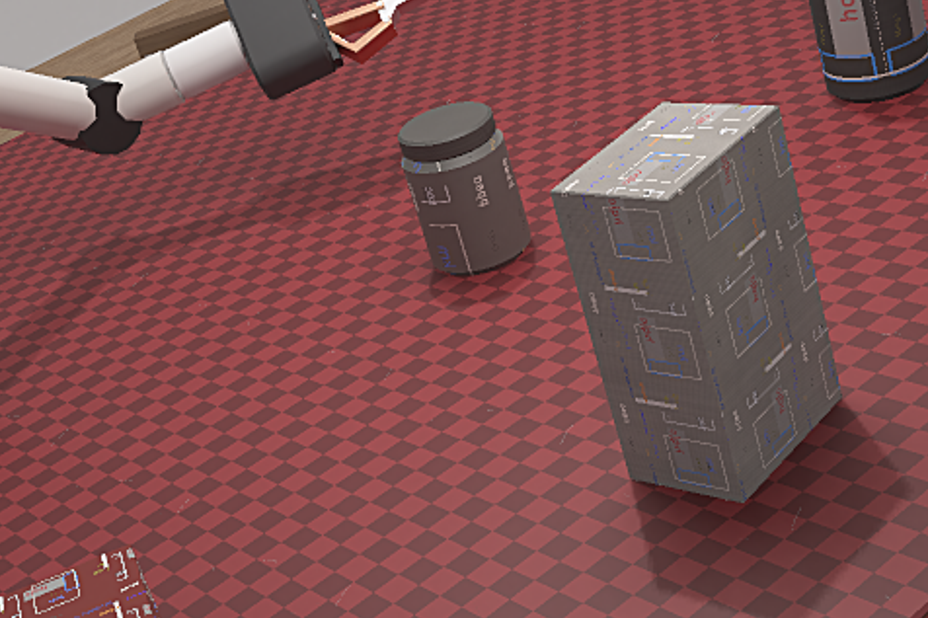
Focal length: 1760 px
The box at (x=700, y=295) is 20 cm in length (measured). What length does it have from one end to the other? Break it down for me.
True span ≈ 20.0 cm (given)
There's nothing to calculate: the length is 20.0 cm.
